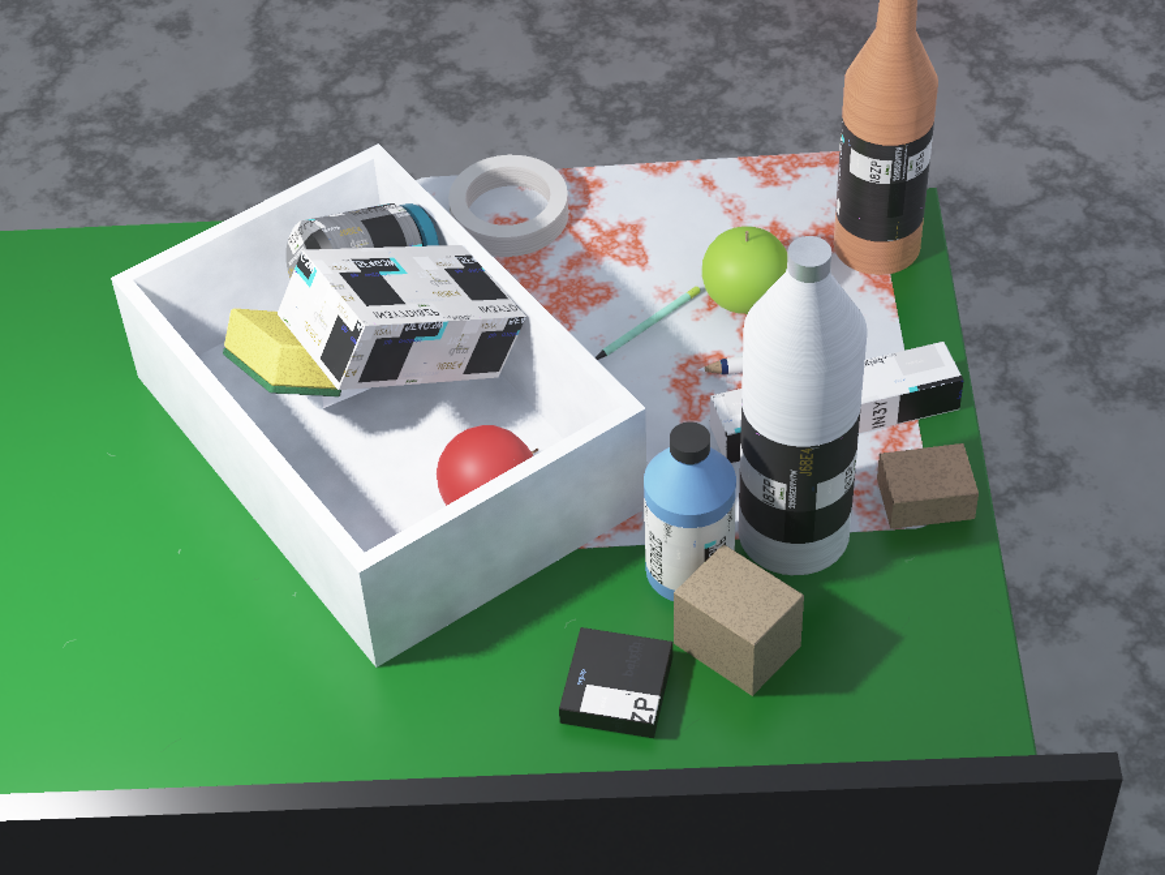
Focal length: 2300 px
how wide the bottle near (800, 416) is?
0.09 metres, roughly.
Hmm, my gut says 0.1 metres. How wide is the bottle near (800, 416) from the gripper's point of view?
My estimate is 0.09 metres.
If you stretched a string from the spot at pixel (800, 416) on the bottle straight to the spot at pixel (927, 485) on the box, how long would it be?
Somewhere around 0.2 metres.
